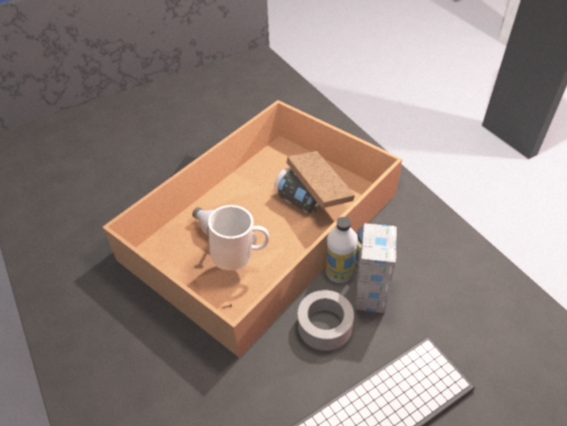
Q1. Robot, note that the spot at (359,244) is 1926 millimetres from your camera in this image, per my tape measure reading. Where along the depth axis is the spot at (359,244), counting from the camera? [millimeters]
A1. 1926

